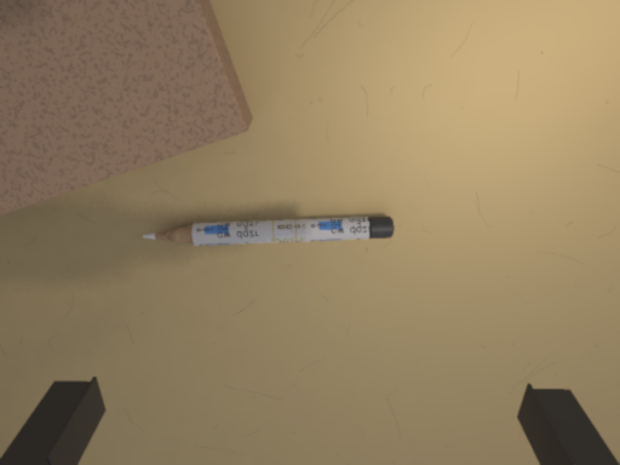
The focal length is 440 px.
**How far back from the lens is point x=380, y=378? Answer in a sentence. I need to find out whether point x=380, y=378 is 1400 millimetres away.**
Along the camera's viewing axis, point x=380, y=378 is 250 millimetres out.

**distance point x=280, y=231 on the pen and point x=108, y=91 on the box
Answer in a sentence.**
The segment joining point x=280, y=231 on the pen and point x=108, y=91 on the box has a length of 89 millimetres.

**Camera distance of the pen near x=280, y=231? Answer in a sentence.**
The z-distance from the camera to the pen near x=280, y=231 is 201 millimetres.

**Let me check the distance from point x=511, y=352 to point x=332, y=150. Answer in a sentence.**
A straight line from point x=511, y=352 to point x=332, y=150 would be 155 millimetres long.

